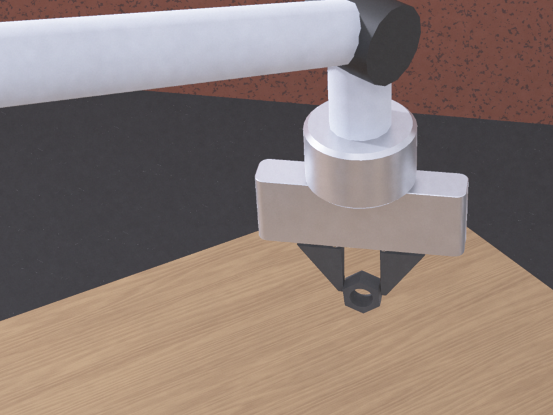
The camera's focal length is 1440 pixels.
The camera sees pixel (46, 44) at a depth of 685 mm.
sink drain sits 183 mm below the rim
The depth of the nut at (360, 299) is 1036 mm.
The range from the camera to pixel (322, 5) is 852 mm.
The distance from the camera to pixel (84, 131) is 3014 mm.
